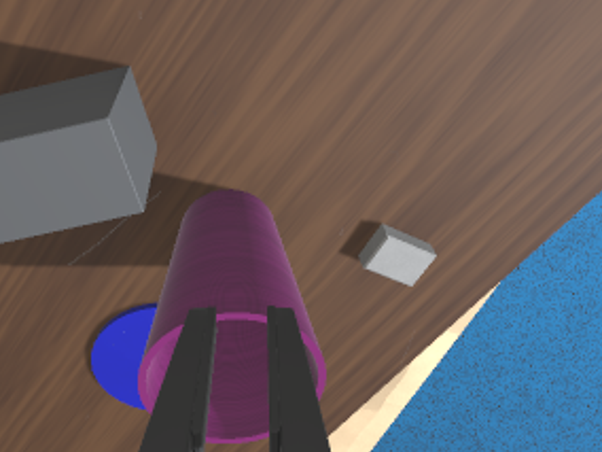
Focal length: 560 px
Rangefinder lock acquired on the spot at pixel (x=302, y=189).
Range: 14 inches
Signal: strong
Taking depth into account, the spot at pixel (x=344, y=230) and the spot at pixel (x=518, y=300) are 60.9 inches apart.
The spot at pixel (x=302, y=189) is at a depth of 14 inches.
